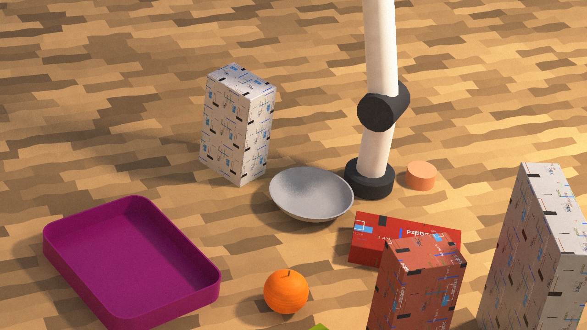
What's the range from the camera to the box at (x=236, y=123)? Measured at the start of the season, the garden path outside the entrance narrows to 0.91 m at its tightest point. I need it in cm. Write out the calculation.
True size: about 19.1 cm
Endpoints: (228, 180), (243, 67)
Size in pixels = sqrt((243 - 228)^2 + (180 - 67)^2) = 114 px
Focal length: about 1210 px
Distance from the camera = focal length * true size / size in pixels = 1210 * 19.1 / 114 = 202.7 cm
